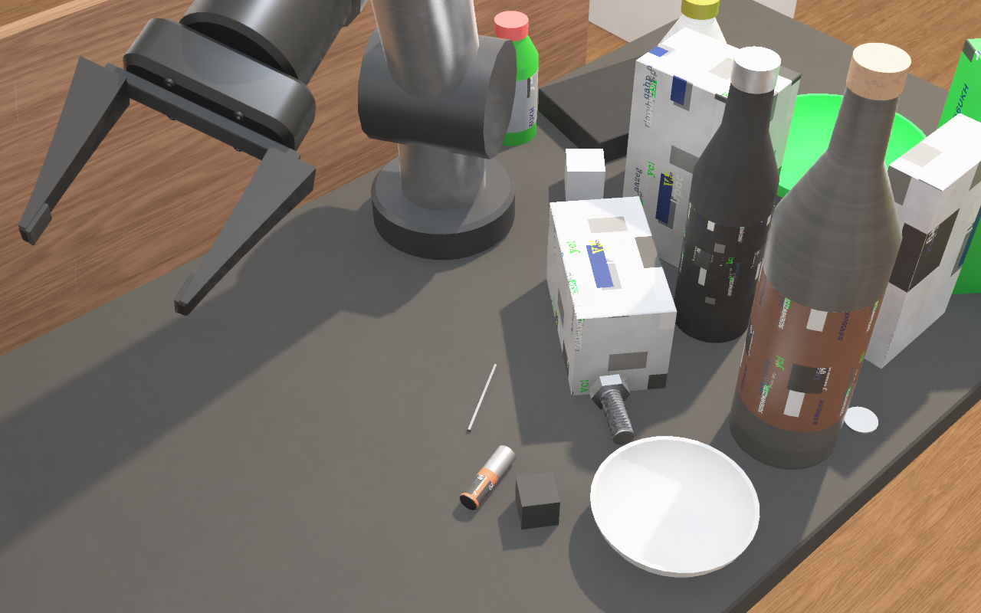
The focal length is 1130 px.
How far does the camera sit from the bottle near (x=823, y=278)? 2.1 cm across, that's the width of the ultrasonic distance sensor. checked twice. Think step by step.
Physical span ≈ 7.4 cm
Edge pixels: (768, 235), (891, 274)
Span in pixels = √((891 - 768)² + (274 - 235)²) = 129 px
Depth = focal length · physical span / span in pixels = 1130 · 7.4 / 129 = 64.8 cm
